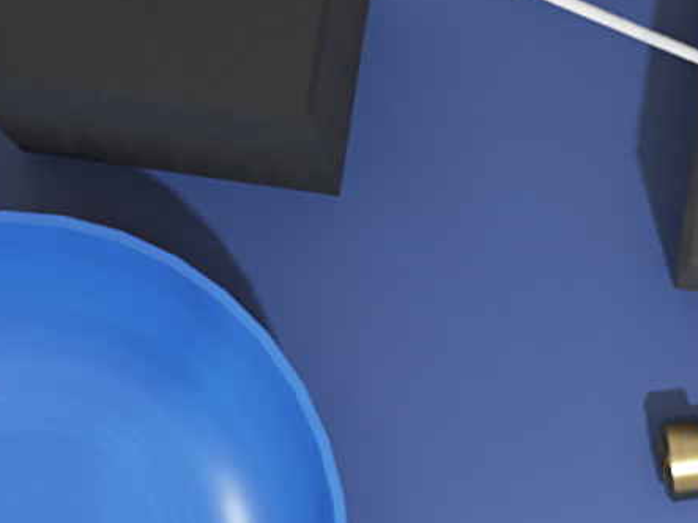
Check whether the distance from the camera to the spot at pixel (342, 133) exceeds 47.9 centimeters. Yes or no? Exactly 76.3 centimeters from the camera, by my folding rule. yes
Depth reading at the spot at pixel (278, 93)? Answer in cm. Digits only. 65.6
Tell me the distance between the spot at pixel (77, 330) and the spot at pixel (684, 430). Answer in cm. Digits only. 18.1
